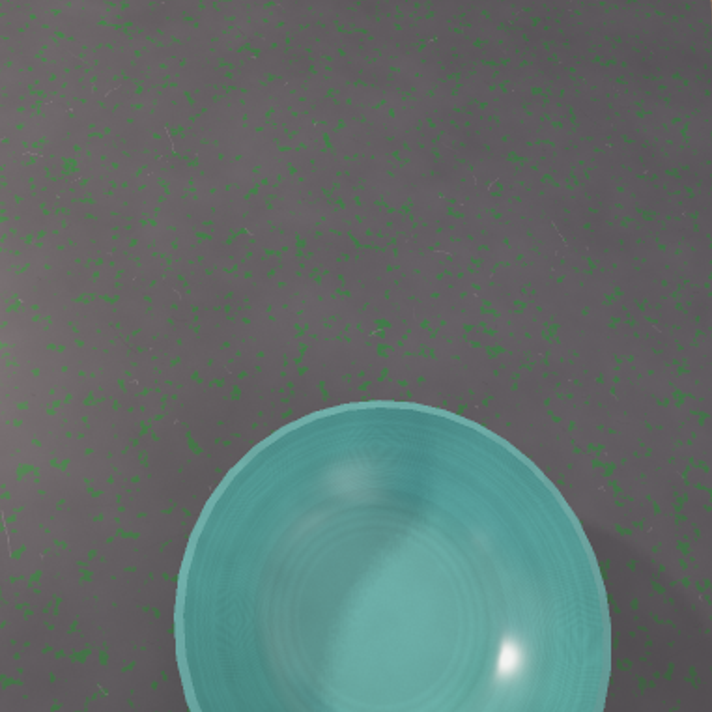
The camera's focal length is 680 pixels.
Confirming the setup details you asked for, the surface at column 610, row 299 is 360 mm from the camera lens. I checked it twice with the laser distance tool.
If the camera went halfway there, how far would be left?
180 mm
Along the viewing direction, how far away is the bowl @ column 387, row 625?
264 mm
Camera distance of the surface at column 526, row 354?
337 mm
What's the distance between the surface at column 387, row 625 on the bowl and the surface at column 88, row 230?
230 mm
